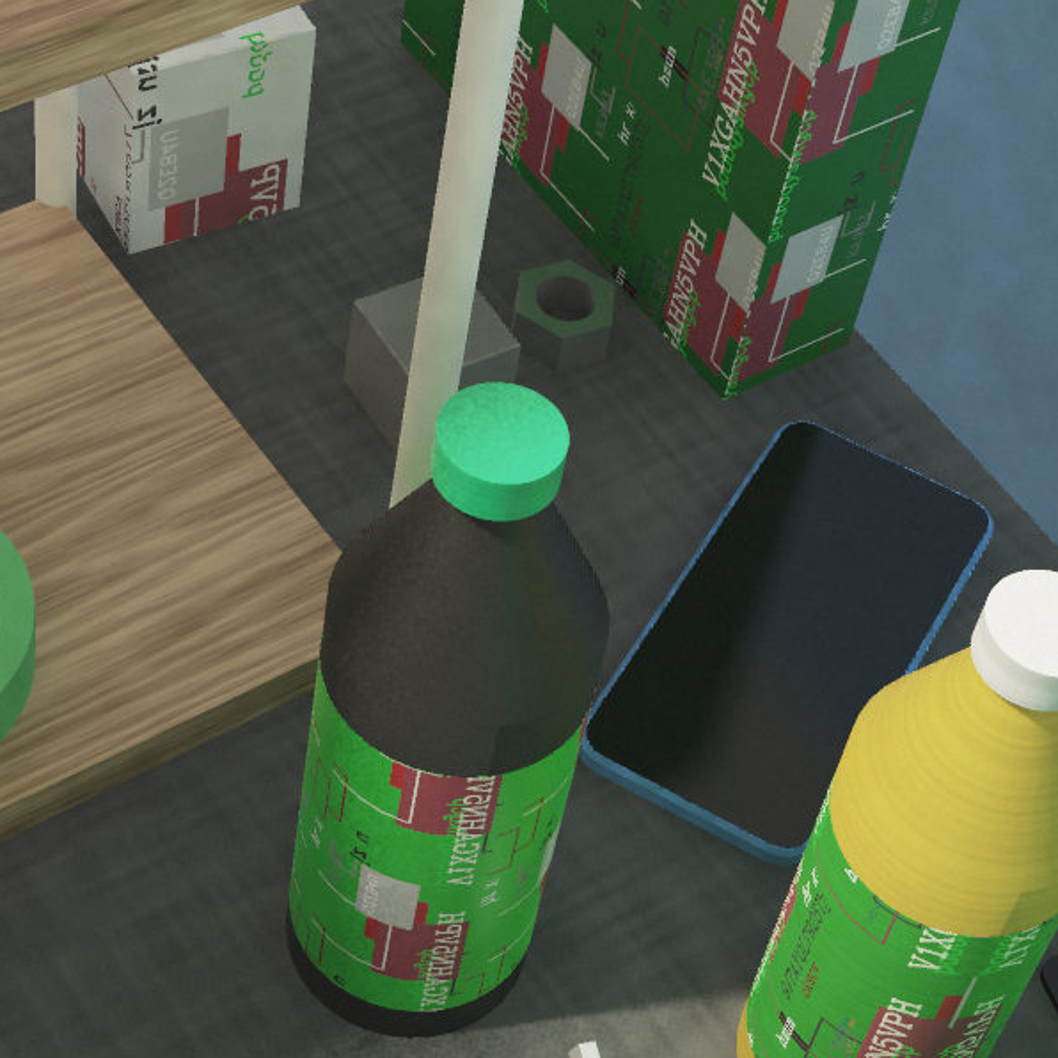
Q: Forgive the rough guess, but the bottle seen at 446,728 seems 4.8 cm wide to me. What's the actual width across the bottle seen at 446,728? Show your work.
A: Distance ≈ 67.1 cm
Endpoints: (315, 691), (584, 728)
Size in the image = √((584 − 315)² + (728 − 691)²) = 272 px
Focal length ≈ 2770 px
Physical size = distance × size in the image ÷ focal length = 67.1 × 272 ÷ 2770 = 6.6 cm
